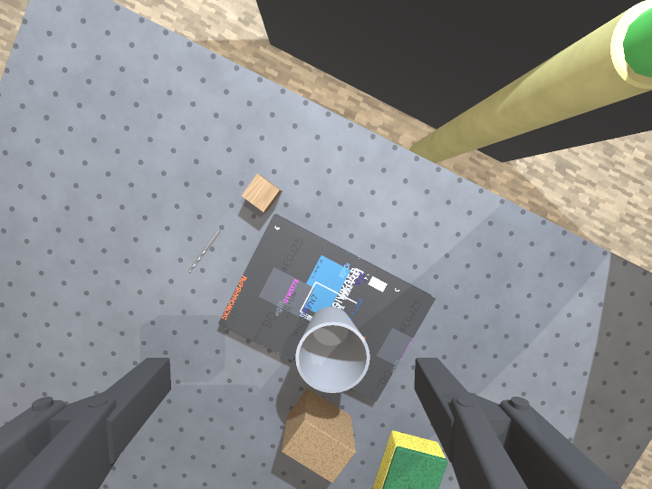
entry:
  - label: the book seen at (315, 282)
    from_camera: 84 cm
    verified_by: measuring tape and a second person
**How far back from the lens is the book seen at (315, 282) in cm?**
84 cm

